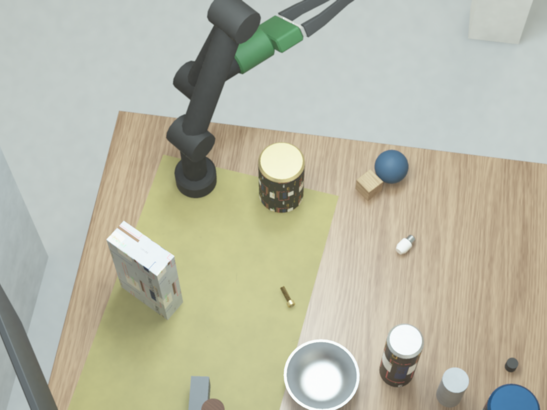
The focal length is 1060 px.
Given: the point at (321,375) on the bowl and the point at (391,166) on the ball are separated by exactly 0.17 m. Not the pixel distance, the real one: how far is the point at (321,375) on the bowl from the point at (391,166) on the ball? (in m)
0.17

